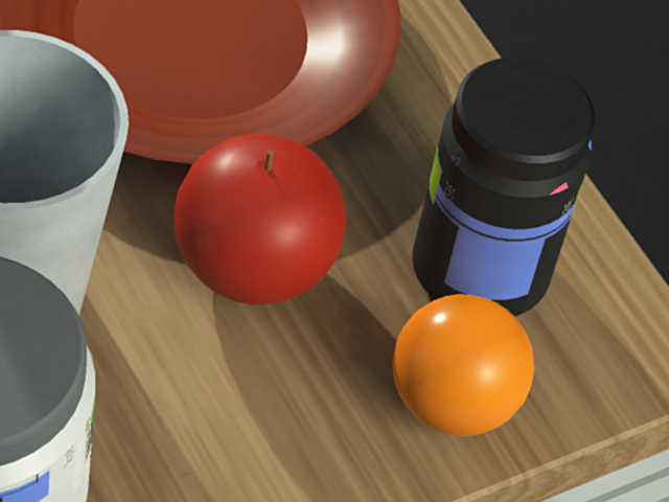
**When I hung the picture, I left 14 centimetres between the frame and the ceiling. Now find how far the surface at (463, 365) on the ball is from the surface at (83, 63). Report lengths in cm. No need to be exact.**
19 centimetres

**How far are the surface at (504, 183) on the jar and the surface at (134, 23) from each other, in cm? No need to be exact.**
23 centimetres

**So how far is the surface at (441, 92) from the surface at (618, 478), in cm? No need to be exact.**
75 centimetres

